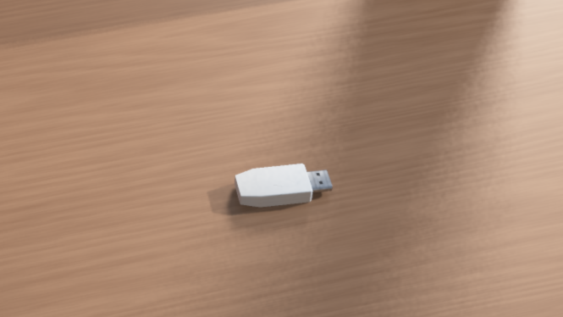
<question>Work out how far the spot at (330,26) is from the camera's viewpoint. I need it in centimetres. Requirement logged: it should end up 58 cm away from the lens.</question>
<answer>61.8 cm</answer>
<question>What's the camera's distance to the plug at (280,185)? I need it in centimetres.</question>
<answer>55.5 cm</answer>
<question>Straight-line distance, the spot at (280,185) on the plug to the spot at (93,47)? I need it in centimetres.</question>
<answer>9 cm</answer>
